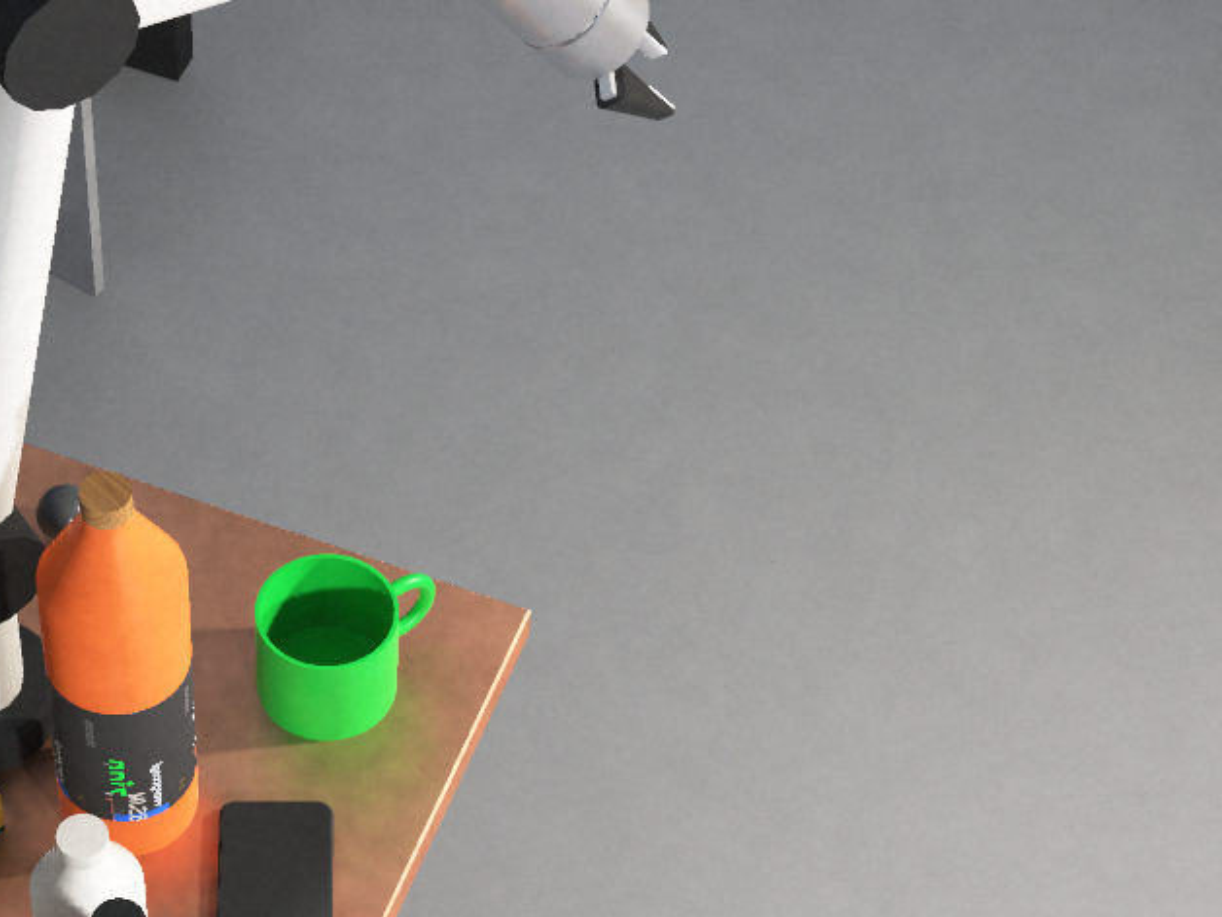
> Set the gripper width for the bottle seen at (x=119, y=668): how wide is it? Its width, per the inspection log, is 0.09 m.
According to the information above, 0.09 m.
